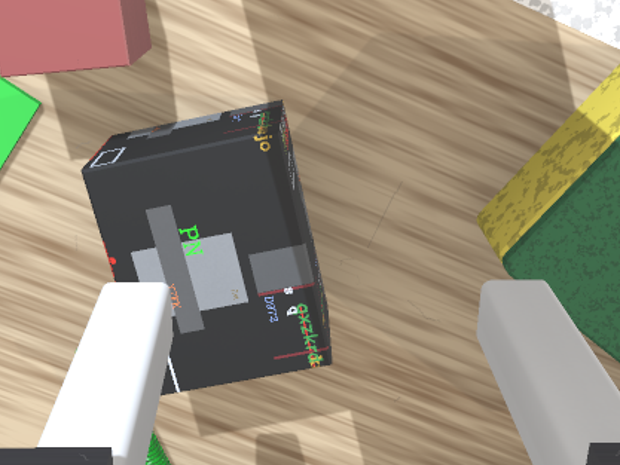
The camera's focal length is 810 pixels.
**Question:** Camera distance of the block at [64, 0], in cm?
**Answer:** Relative to the camera, the block at [64, 0] sits at a depth of 20.3 cm.

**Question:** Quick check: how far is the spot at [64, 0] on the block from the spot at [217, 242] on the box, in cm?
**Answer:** Straight-line distance, the spot at [64, 0] on the block to the spot at [217, 242] on the box: 7.5 cm.

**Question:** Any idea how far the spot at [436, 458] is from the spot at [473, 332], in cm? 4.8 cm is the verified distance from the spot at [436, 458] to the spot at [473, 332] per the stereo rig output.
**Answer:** Measured point to point, the spot at [436, 458] and the spot at [473, 332] are 4.8 cm apart.

